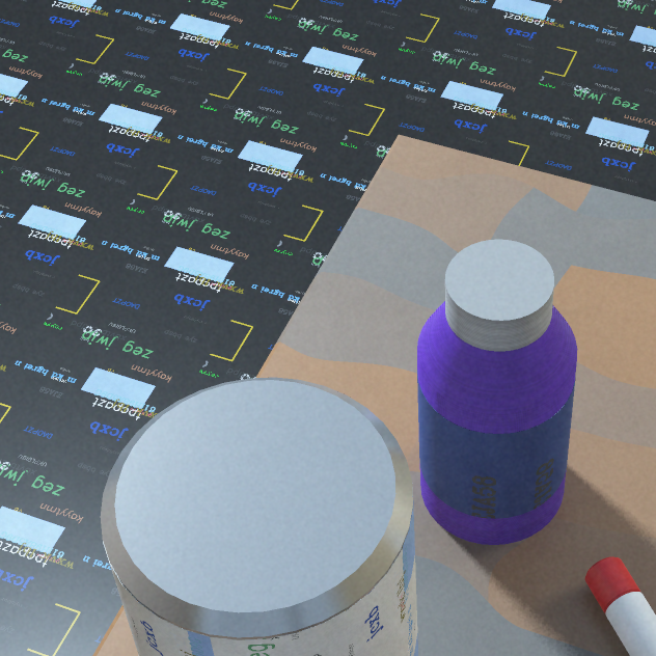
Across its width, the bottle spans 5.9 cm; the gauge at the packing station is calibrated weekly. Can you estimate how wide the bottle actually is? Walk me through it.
Physical size ≈ 5.9 cm (your figure)
No estimate is needed, so the answer is 5.9 cm.
